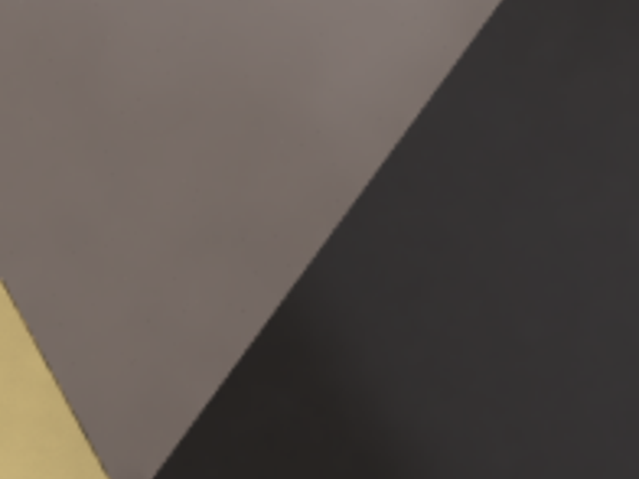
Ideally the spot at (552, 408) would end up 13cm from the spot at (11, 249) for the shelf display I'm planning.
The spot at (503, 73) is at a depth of 55cm.
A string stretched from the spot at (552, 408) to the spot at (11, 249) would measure 85cm.
